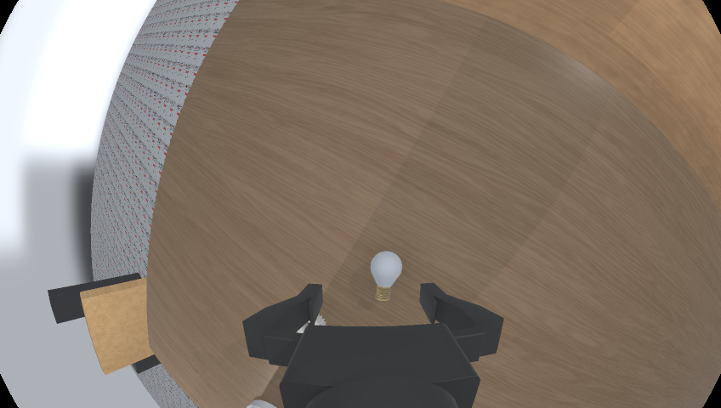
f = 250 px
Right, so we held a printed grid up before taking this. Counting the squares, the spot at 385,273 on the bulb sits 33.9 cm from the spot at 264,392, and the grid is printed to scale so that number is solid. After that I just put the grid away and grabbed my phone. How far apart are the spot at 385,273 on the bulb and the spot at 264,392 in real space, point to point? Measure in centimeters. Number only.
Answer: 33.9
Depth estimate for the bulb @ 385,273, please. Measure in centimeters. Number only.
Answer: 22.3
